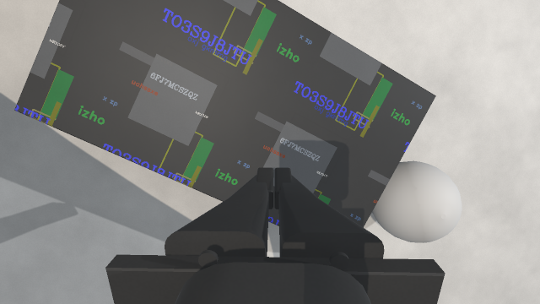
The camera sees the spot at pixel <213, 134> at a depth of 16.8 cm.
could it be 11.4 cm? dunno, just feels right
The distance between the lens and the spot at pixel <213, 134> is 16.8 cm.
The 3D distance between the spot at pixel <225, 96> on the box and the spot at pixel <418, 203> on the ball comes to 15.6 cm.
